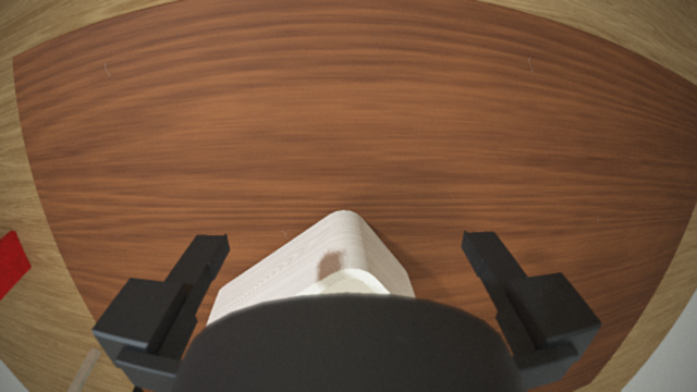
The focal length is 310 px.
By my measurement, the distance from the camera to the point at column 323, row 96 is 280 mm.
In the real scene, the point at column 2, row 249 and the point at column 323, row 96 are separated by 2706 mm, point to point.
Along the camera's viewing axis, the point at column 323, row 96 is 280 mm out.
